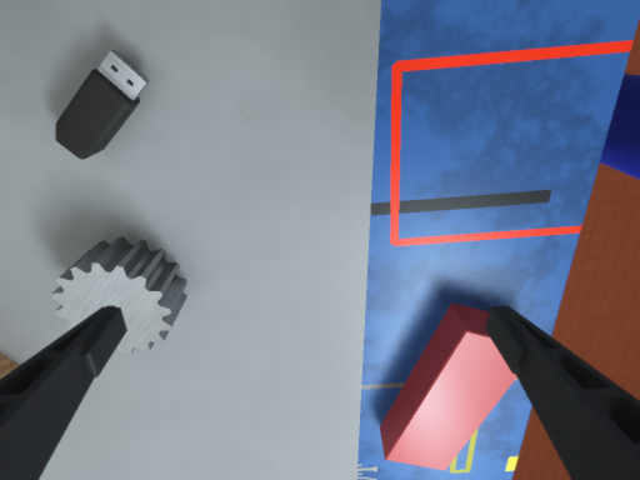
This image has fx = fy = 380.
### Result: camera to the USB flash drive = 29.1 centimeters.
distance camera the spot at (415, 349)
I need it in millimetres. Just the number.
200

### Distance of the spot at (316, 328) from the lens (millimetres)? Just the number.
192

